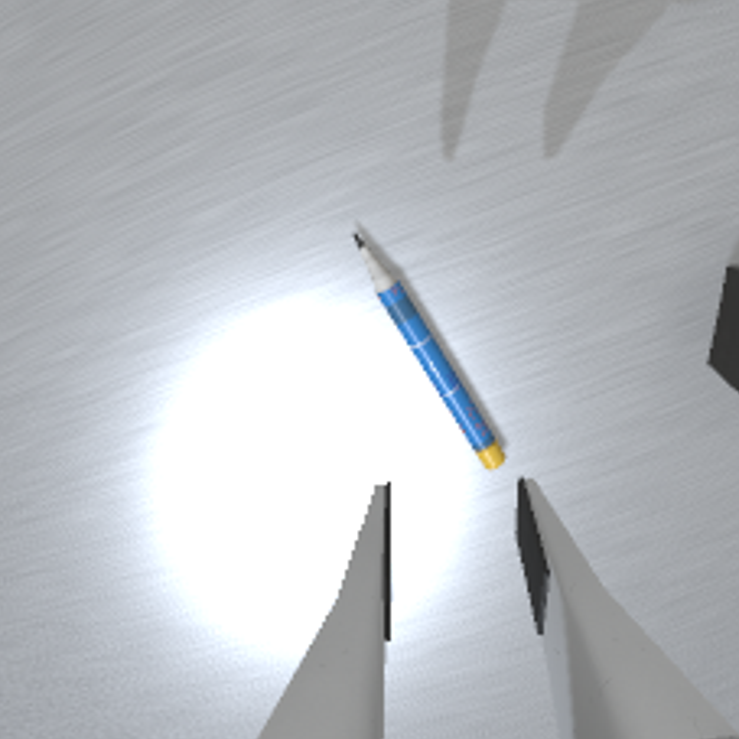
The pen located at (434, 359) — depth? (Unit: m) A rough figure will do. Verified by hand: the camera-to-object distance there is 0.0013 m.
That 0.0013 m doesn't fit this picture. I'd estimate 0.26 m.

